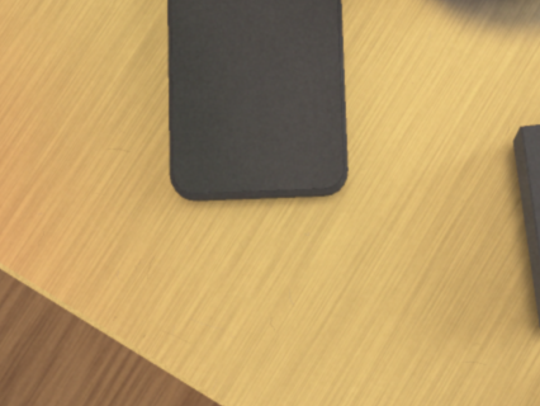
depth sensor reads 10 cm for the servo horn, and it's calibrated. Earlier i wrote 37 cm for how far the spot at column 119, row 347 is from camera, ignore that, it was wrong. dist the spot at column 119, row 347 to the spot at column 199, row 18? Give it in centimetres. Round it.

Measured in 3D, the distance from the spot at column 119, row 347 to the spot at column 199, row 18 is 67 cm.

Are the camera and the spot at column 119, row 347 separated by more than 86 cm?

yep

